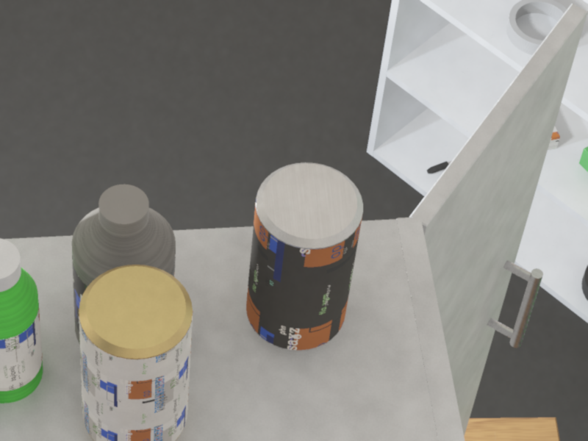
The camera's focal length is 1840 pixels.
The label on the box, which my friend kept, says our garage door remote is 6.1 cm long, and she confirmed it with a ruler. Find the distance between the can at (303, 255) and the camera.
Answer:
111.4 cm.
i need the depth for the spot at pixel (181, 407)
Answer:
112.8 cm.
